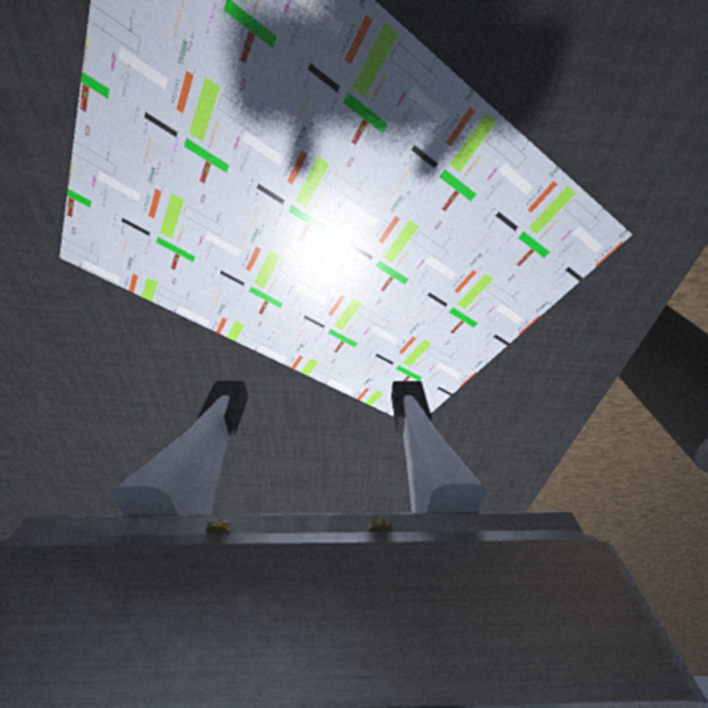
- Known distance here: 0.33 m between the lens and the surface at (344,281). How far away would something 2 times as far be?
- 0.66 m
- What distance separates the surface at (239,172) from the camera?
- 0.276 m
